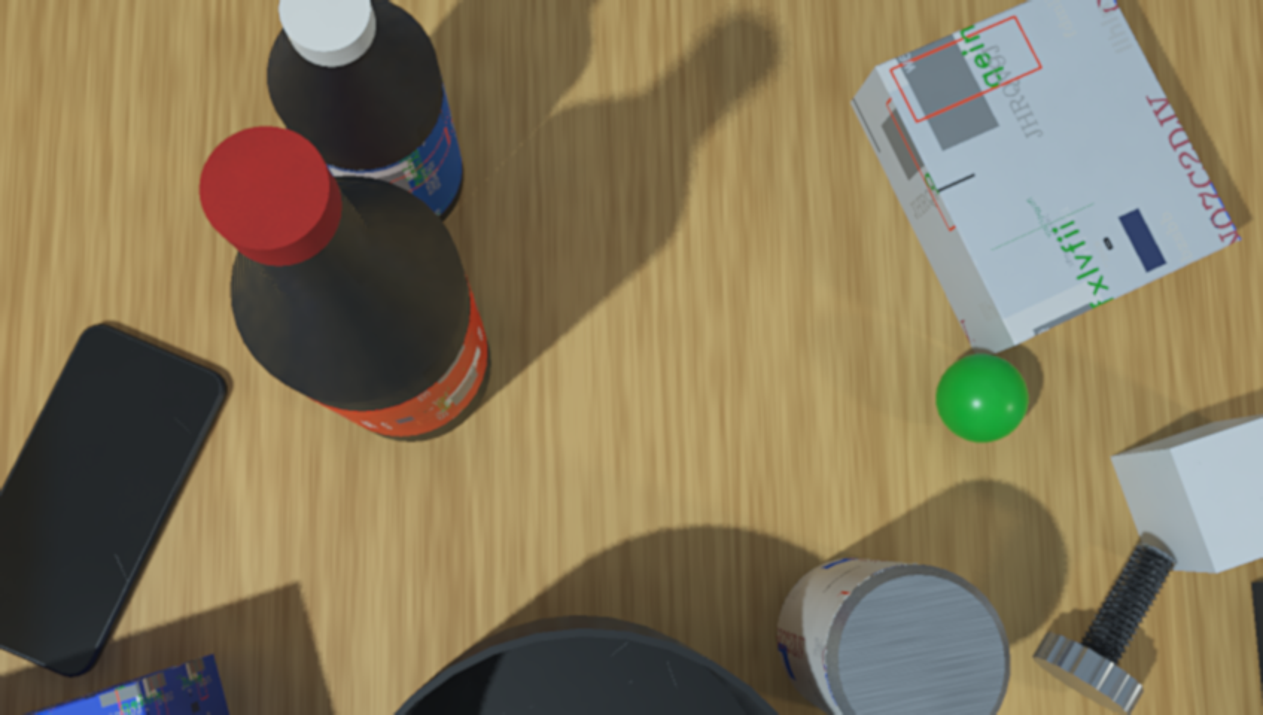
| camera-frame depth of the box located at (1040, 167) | 559 millimetres |
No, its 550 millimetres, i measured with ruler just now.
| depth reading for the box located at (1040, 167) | 550 millimetres |
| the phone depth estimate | 541 millimetres |
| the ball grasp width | 41 millimetres |
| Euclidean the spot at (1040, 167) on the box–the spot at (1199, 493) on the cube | 162 millimetres |
